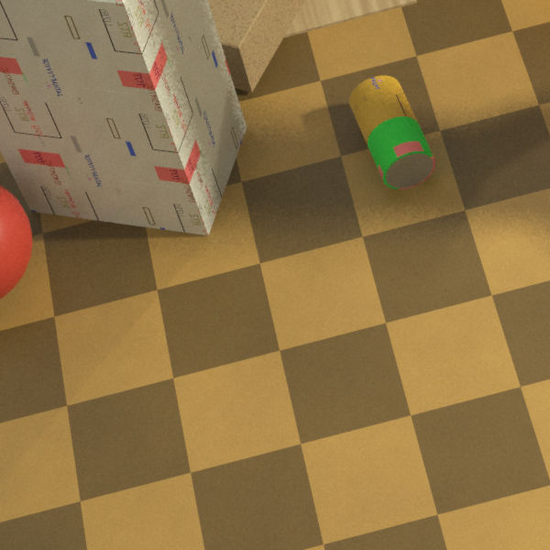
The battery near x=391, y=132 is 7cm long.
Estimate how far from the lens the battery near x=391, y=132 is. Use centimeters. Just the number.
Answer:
103
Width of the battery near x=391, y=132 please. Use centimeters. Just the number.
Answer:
3
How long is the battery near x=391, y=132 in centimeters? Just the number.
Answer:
7
